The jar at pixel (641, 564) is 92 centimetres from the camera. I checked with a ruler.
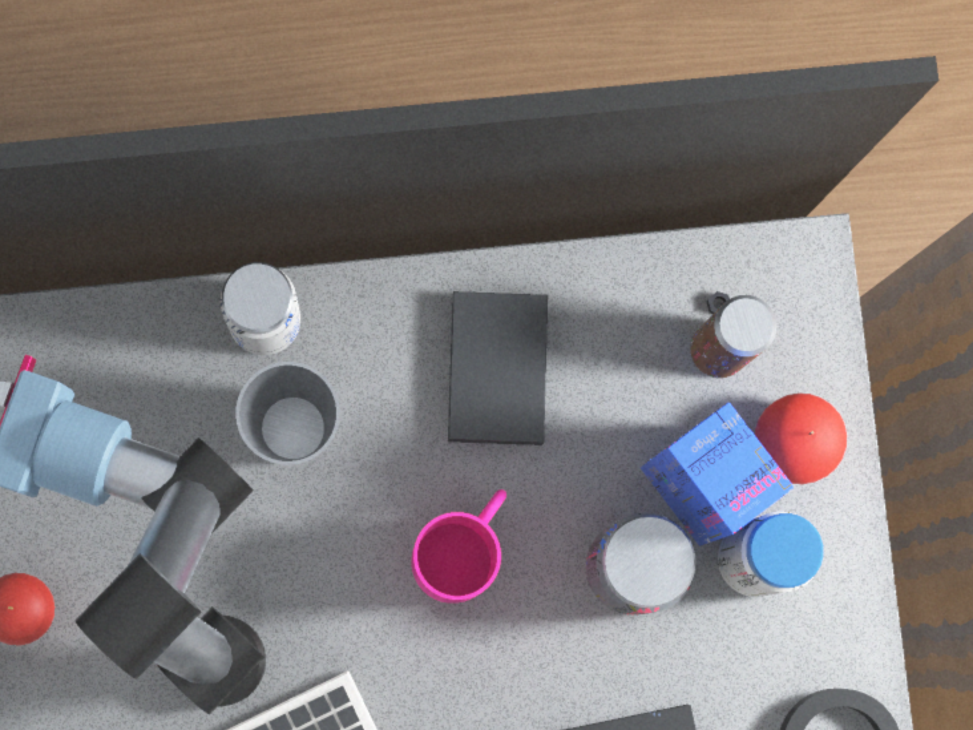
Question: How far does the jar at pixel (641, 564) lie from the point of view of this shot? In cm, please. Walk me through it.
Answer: Depth = 92.0 cm (your figure)
So the depth is 92.0 cm.
